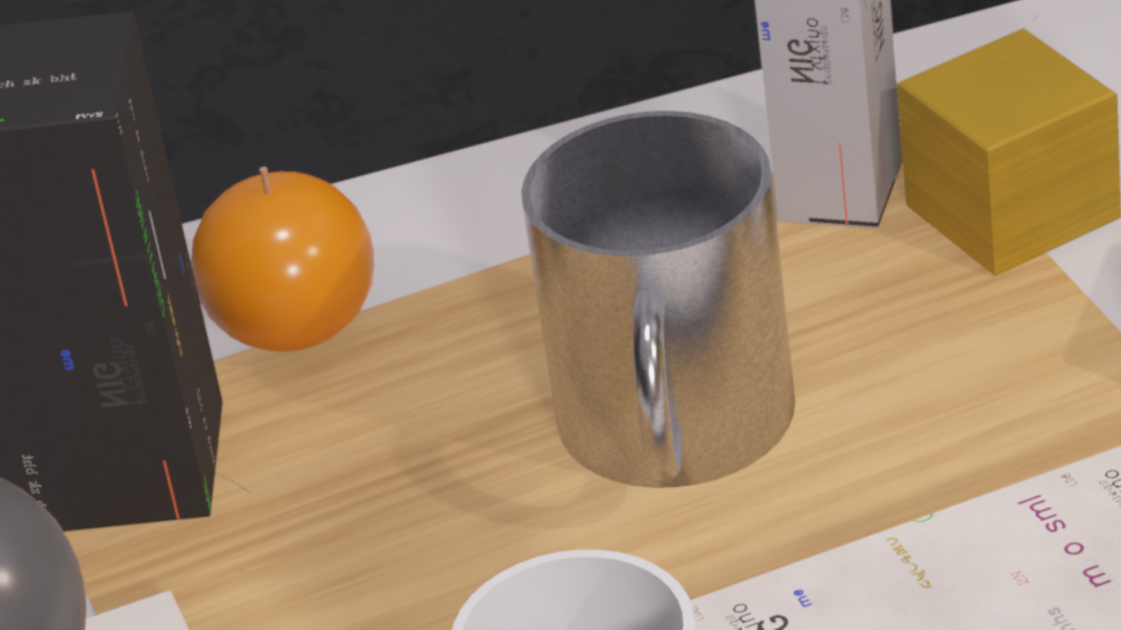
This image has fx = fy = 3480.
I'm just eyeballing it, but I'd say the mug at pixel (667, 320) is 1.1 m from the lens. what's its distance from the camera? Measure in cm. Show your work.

True size ≈ 8.0 cm
Edges: (540, 314), (781, 284)
Size in pixels = √((781 - 540)² + (314 - 284)²) = 243 px
Depth = focal length · true size / size in pixels = 3480 · 8.0 / 243 = 114.6 cm
